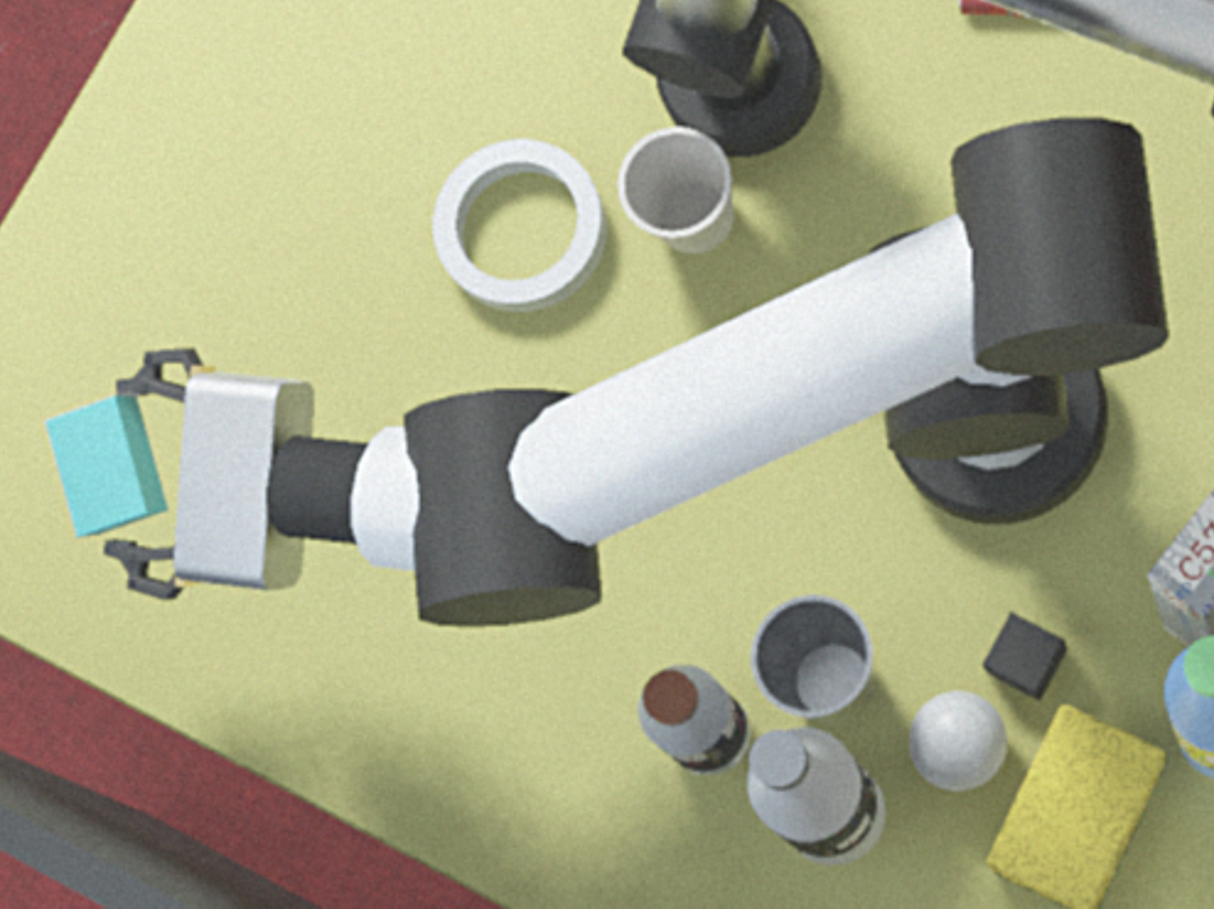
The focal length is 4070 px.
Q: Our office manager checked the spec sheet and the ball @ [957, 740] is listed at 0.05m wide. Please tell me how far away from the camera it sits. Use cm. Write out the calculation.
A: True span = 5.0 cm (given)
Endpoints: (910, 741), (1006, 741)
Span in the image = 1006 - 910 = 96 px
Depth = focal length * true span / span in the image = 4070 * 5.0 / 96 = 212.0 cm
